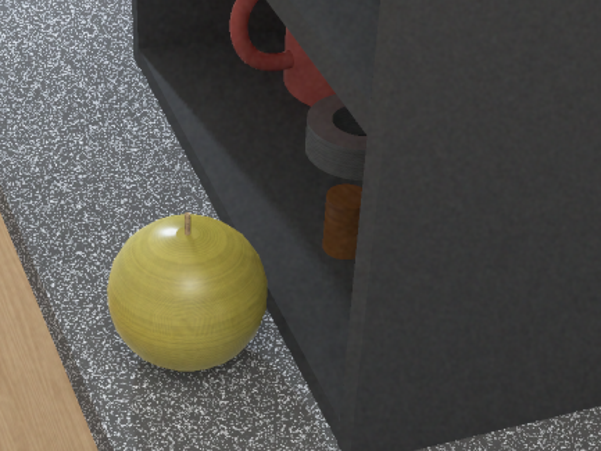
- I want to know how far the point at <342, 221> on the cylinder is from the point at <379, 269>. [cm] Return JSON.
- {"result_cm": 13.8}
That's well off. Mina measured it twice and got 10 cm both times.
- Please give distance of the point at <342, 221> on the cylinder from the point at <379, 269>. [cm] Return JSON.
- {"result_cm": 10}
